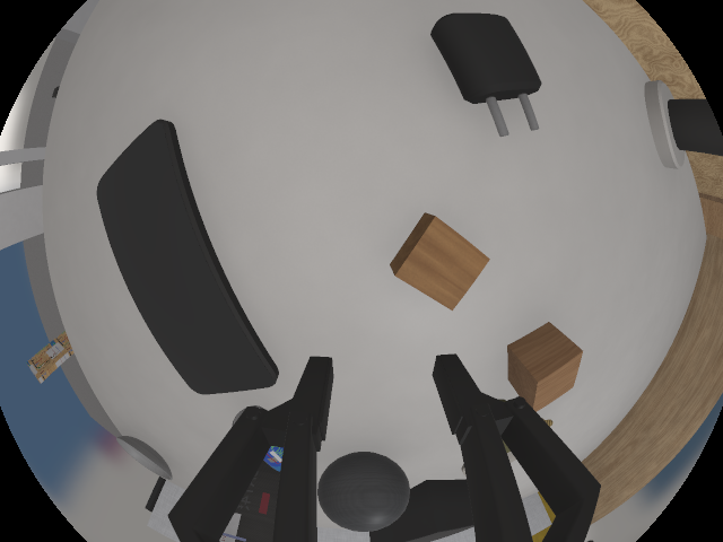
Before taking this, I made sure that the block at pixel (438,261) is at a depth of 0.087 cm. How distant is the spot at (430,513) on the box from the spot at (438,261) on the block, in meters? around 0.252 meters
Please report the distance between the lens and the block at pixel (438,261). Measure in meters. I think there's been a mix-up: it looks like 0.087 meters, not 0.087 cm.
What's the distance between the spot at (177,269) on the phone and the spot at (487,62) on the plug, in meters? around 0.154 meters
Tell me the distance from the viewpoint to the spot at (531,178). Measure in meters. around 0.089 meters
